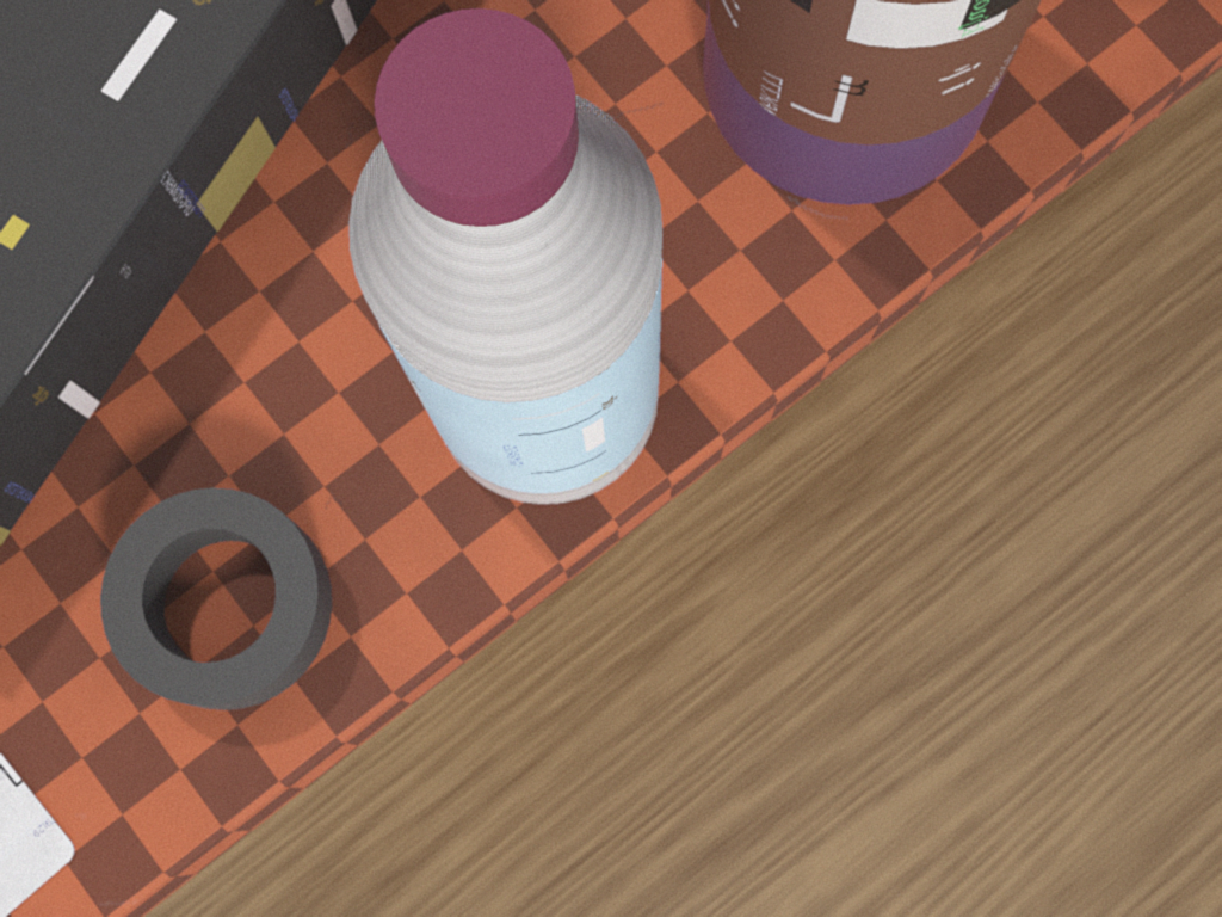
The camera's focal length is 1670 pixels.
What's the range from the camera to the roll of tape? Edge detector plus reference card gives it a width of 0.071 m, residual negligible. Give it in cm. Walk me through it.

Physical span ≈ 7.1 cm (from the question)
Edges: (135, 521), (294, 681)
Span in the image = sqrt((294 - 135)^2 + (681 - 521)^2) = 226 px
Distance = focal length * physical span / span in the image = 1670 * 7.1 / 226 = 52.5 cm
